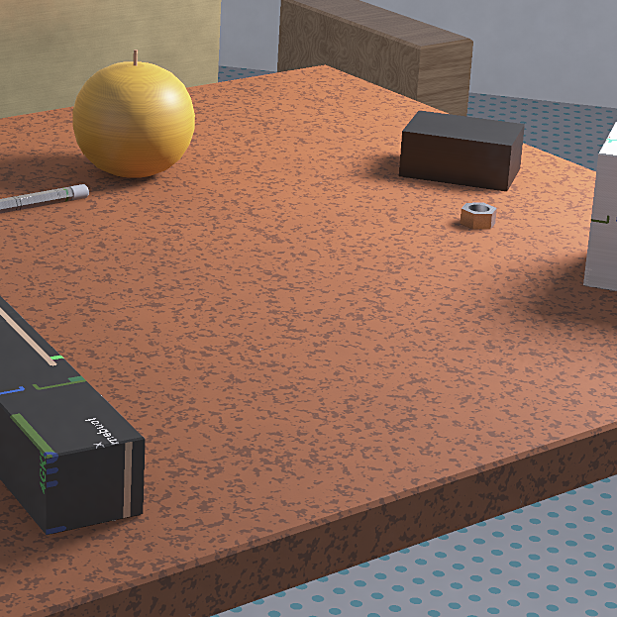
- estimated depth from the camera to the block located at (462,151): 1.221 m
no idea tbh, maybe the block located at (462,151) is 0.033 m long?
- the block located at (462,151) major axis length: 0.076 m
